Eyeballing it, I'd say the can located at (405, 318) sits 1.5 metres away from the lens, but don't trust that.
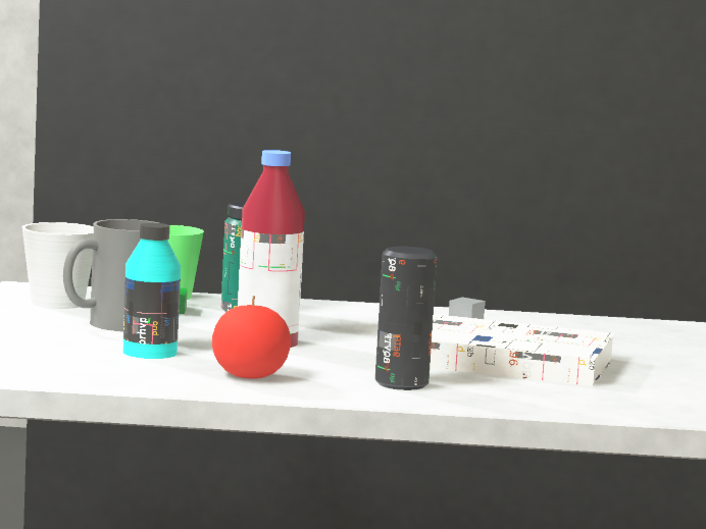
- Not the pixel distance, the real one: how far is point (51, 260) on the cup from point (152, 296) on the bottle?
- 0.26 metres
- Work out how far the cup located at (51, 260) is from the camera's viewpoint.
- 2.39 metres
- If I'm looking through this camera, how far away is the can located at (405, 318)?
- 2.09 metres
